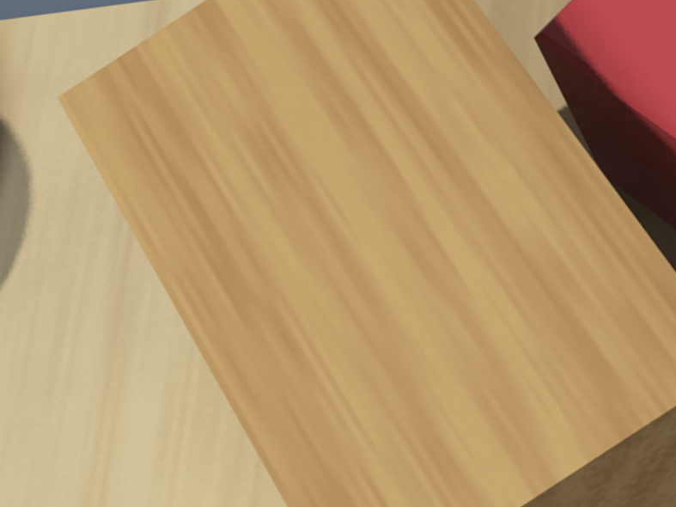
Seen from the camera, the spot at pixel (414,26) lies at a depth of 36.6 centimetres.
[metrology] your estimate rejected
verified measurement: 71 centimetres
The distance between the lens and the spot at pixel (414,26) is 71 centimetres.
